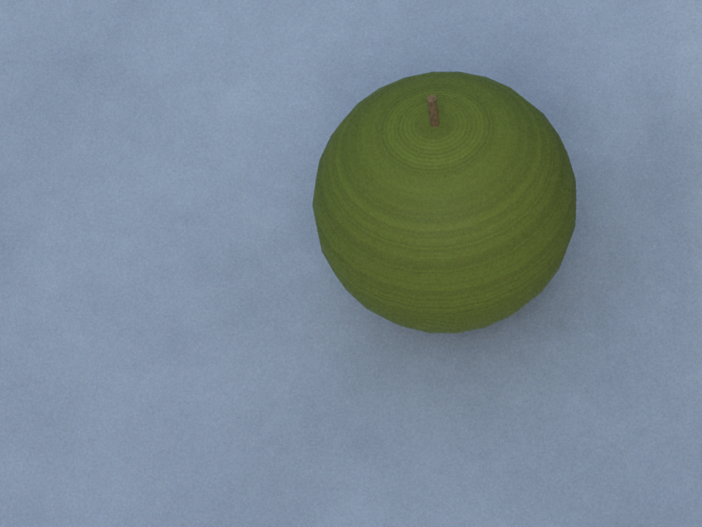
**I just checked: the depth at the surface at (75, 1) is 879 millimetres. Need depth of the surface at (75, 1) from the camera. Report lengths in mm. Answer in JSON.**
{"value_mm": 879}

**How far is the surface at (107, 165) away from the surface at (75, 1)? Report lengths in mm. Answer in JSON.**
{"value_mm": 97}

